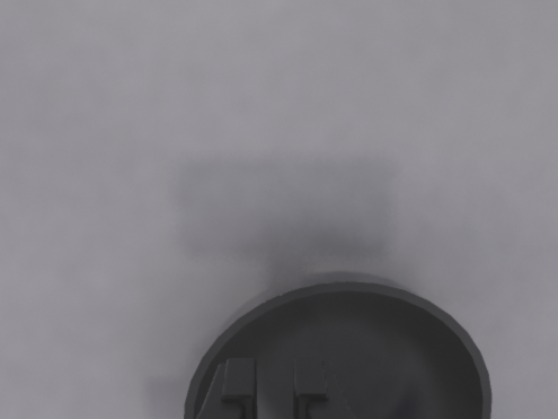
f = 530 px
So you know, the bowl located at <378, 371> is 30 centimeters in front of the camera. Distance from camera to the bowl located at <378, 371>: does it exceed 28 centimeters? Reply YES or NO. YES
